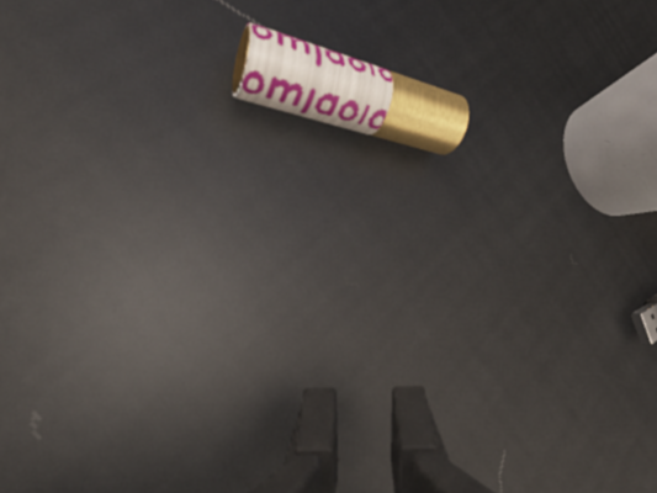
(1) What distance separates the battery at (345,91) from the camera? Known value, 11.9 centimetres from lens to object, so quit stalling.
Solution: 11.9 centimetres
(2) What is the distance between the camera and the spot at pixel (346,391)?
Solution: 12.1 centimetres
